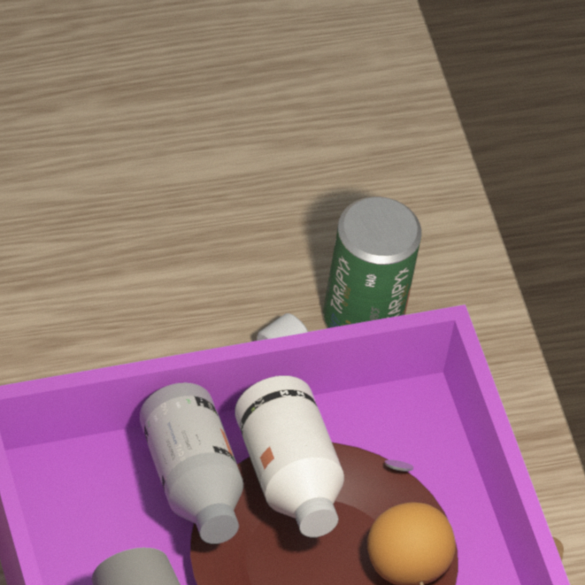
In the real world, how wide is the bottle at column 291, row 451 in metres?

Around 0.06 metres, I'd say.

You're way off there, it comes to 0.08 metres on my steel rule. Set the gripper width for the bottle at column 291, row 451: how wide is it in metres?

It's 0.08 metres, as stated.

